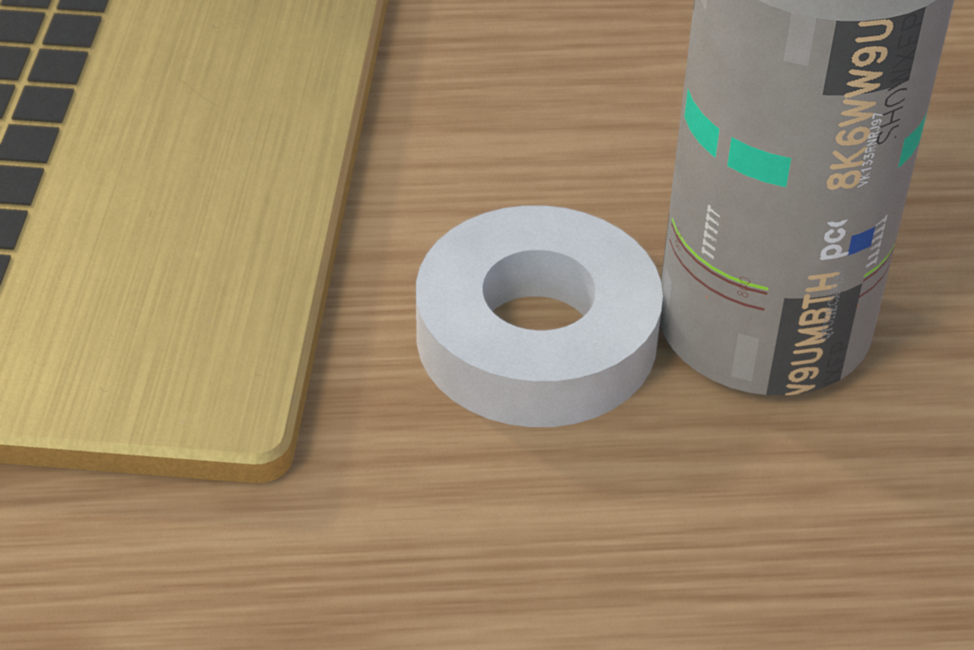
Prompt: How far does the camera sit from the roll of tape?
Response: Around 0.503 meters

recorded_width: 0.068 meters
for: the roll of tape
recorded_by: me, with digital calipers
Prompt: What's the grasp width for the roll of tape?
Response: 0.068 meters

